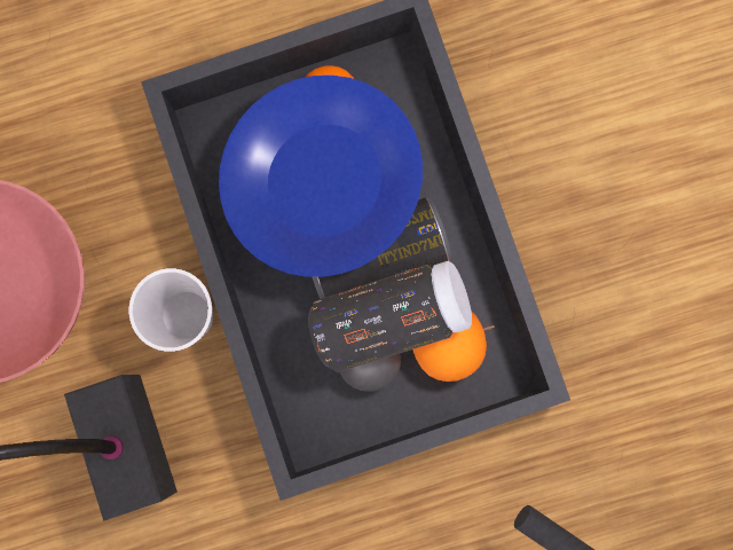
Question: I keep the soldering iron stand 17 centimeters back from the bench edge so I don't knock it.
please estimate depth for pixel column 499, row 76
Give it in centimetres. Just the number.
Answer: 108.8

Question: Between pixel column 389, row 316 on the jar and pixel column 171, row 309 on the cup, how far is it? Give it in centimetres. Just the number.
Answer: 23.3

